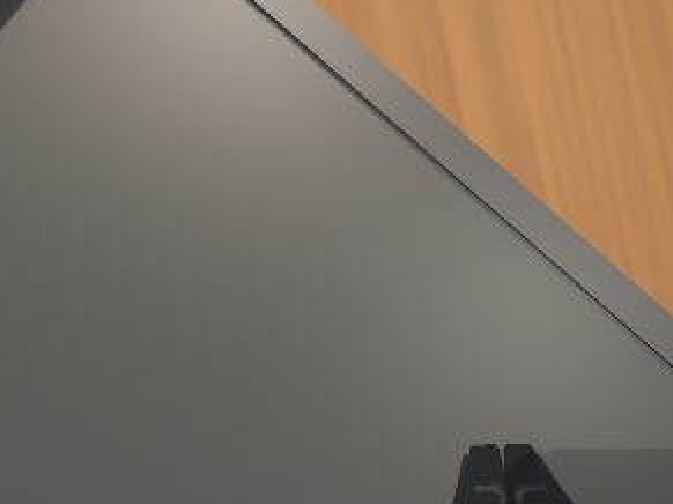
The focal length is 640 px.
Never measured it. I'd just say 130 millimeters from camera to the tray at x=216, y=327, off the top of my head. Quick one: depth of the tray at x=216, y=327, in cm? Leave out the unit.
14.5
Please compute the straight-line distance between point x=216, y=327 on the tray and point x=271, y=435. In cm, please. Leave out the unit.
2.6
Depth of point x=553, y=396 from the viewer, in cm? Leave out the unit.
13.3
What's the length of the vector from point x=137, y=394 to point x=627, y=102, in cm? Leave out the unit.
12.3
